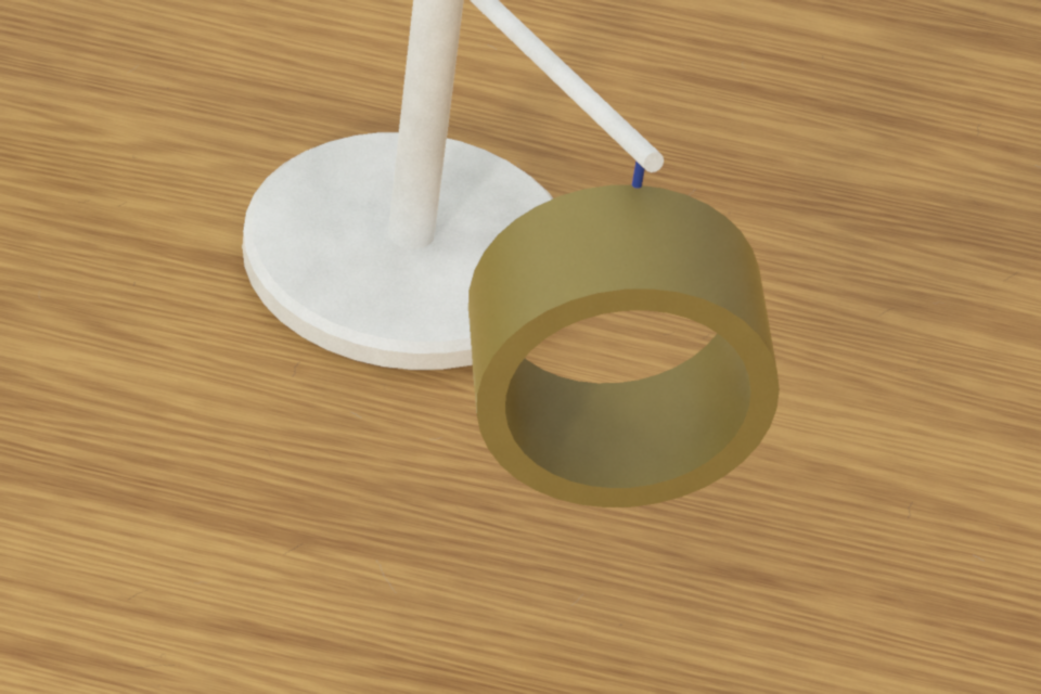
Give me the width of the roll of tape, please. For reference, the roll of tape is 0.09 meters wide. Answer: 0.09 meters
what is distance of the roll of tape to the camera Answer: 1.071 meters
